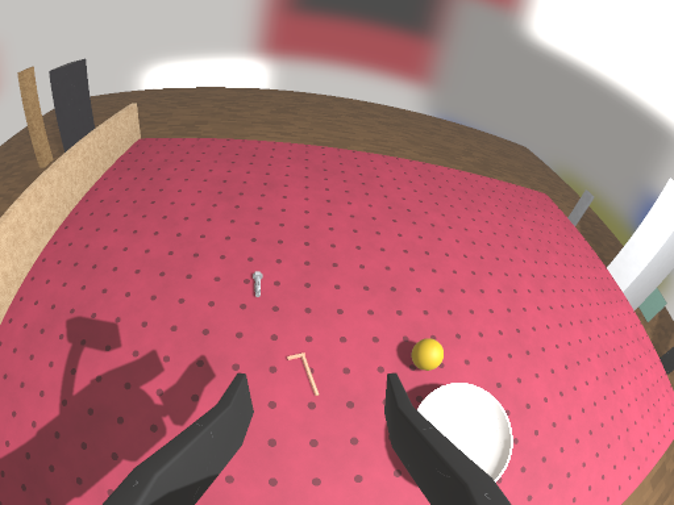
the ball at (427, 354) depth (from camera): 13 inches
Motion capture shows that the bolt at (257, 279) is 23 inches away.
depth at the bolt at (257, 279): 23 inches
